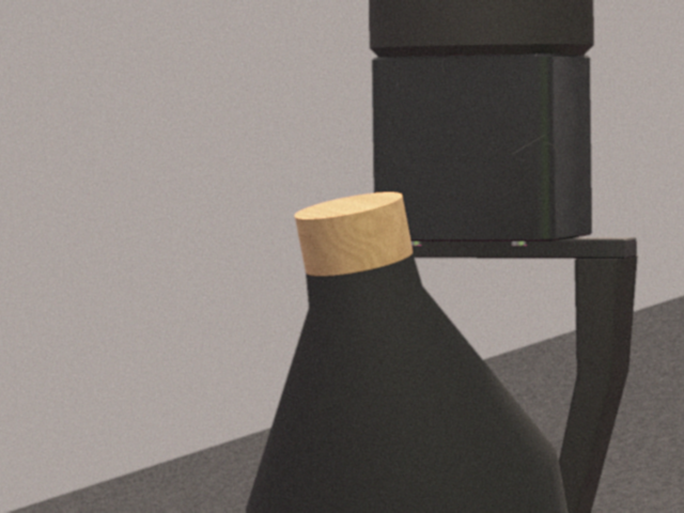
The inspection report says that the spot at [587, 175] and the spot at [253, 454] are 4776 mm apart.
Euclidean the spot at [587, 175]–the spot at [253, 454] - 4776 mm
